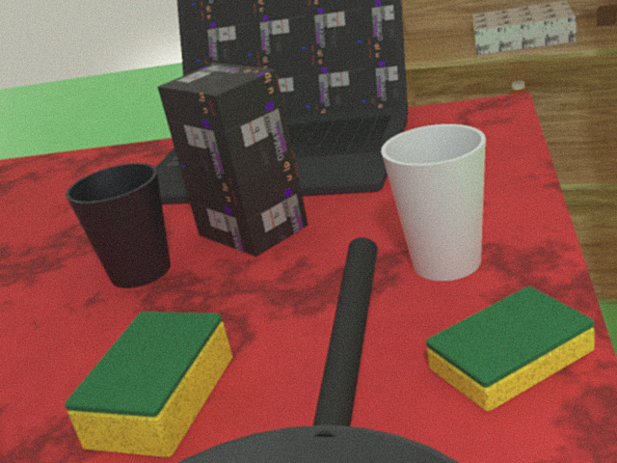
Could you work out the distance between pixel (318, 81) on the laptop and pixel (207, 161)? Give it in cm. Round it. 32 centimetres
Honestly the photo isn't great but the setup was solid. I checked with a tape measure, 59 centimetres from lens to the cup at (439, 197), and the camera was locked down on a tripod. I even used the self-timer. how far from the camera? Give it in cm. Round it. 59 centimetres
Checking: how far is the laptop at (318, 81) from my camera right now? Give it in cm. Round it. 99 centimetres
